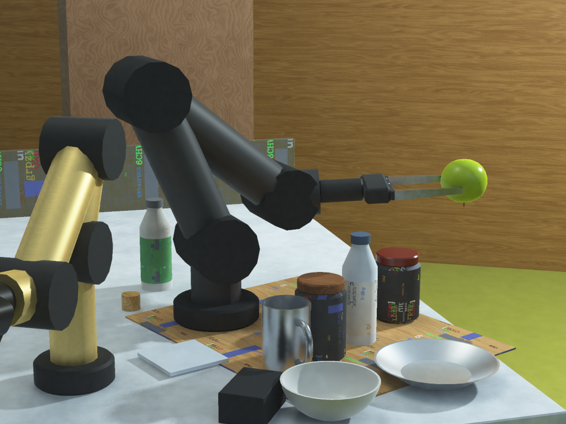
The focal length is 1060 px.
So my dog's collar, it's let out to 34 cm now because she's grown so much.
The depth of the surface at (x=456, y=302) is 387 cm.
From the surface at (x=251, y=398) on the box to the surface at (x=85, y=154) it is 39 cm.
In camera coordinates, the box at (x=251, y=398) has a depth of 132 cm.
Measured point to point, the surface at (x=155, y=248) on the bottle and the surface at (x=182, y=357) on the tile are 36 cm apart.
